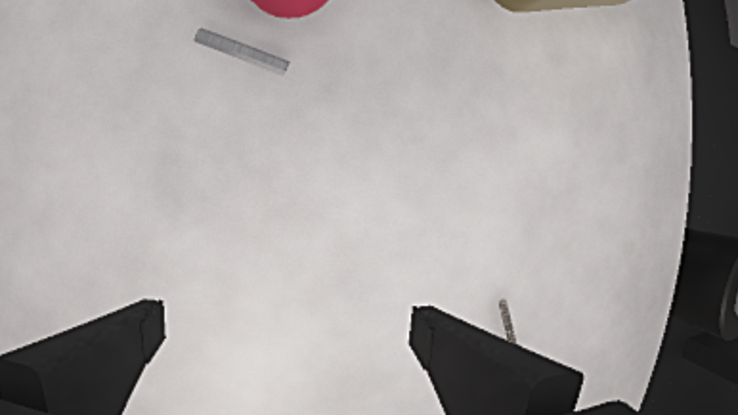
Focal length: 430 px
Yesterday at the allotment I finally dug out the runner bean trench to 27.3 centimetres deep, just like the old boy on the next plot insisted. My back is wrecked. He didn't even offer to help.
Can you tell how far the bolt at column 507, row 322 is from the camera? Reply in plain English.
The bolt at column 507, row 322 is at a depth of 23 centimetres.

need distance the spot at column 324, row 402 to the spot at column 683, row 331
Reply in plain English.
Going straight from the spot at column 324, row 402 to the spot at column 683, row 331 covers 186.7 centimetres.

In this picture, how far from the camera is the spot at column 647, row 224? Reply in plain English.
The spot at column 647, row 224 has a depth from the camera of 25.7 centimetres.

